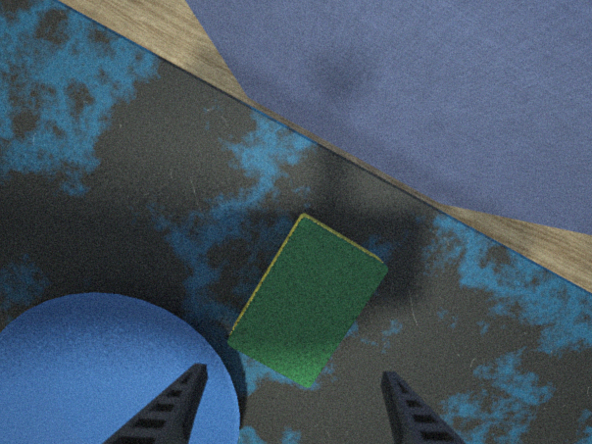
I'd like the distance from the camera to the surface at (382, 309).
8.8 in
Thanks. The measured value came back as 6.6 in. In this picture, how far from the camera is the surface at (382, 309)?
6.6 in
